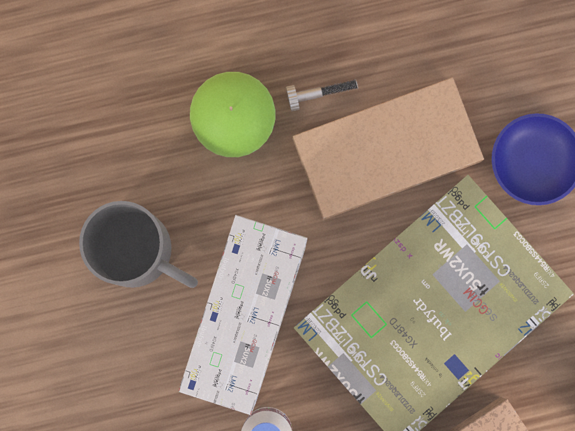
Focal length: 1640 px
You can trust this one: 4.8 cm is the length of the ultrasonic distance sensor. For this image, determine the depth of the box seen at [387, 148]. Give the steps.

True size ≈ 15.9 cm
Endpoints: (307, 178), (468, 118)
Apparent size = sqrt((468 - 307)^2 + (178 - 118)^2) = 172 px
Depth = focal length * true size / apparent size = 1640 * 15.9 / 172 = 151.6 cm
